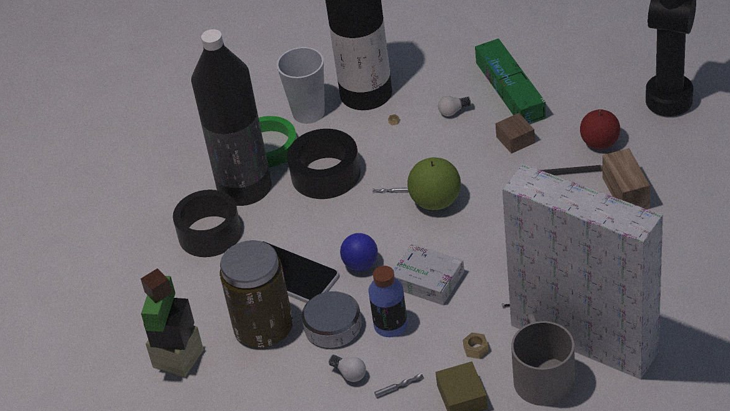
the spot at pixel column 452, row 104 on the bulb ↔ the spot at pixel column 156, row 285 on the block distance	2.2 ft.
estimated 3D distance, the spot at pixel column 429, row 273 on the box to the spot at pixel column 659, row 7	1.8 ft.
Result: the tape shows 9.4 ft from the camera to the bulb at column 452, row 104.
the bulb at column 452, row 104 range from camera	9.4 ft.
